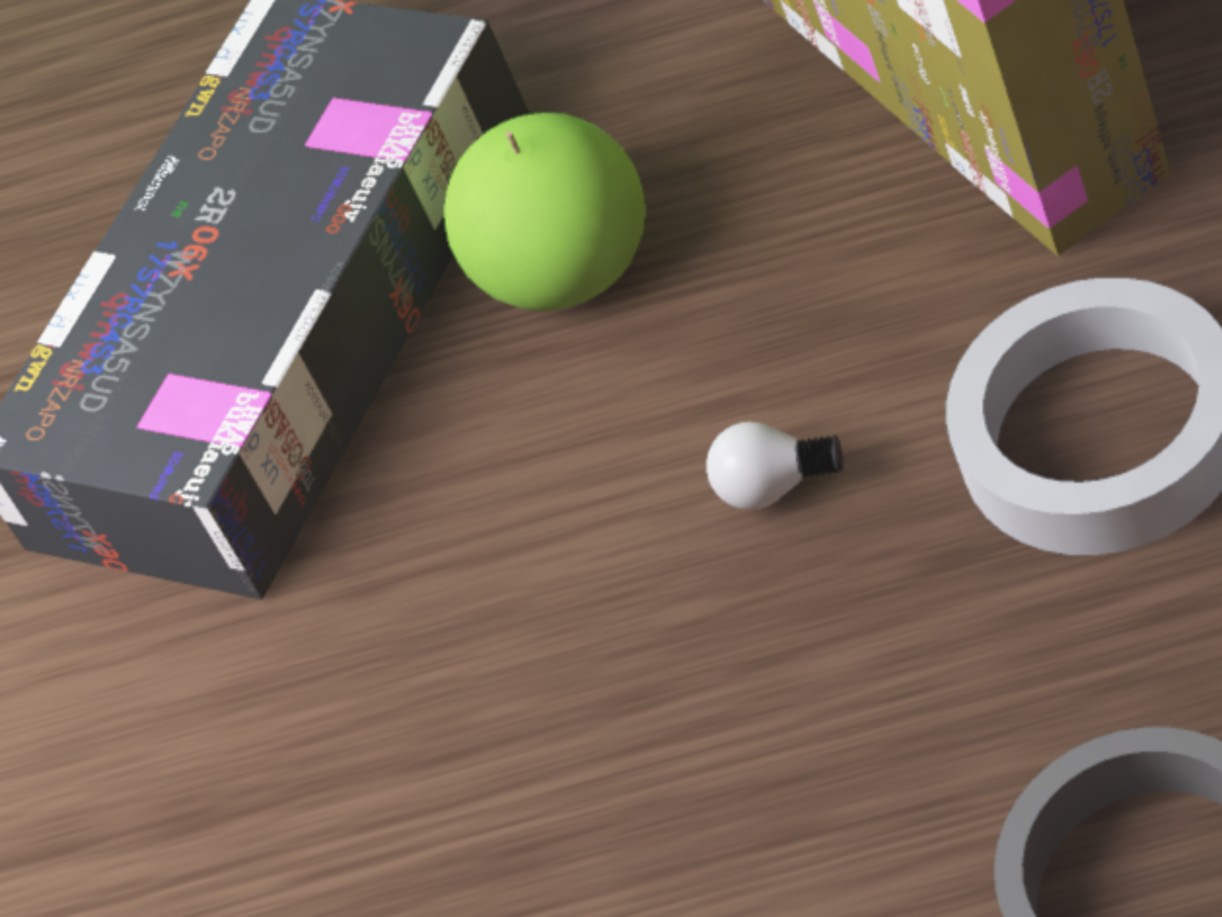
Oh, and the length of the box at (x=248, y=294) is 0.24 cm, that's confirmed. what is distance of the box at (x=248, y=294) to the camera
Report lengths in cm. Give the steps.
0.24 cm can't be right, so I'll go by the picture.
Real size ~ 24.2 cm
Endpoints: (95, 563), (402, 10)
Size in the image = sqrt((402 - 95)**2 + (563 - 10)**2) = 633 px
Focal length ~ 3830 px
Depth = focal length * real size / size in the image = 3830 * 24.2 / 633 = 146.4 cm
